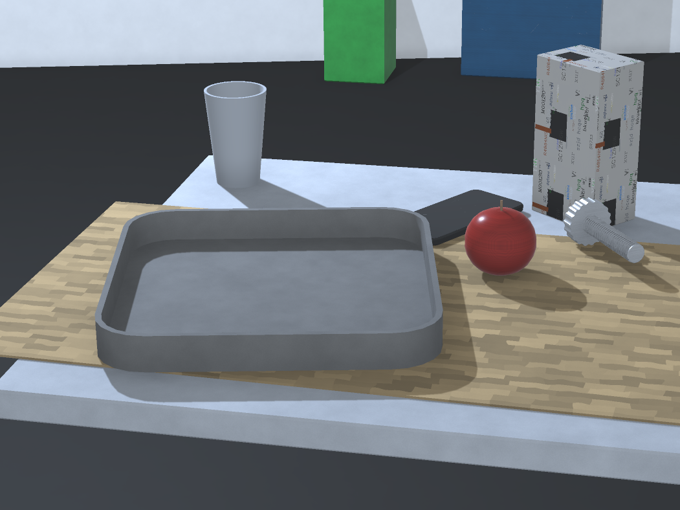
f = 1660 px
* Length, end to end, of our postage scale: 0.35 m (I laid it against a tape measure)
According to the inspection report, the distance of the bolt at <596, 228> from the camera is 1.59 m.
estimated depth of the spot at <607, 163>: 1.64 m.
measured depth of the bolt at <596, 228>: 1.59 m.
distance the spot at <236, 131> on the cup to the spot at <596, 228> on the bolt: 0.41 m.
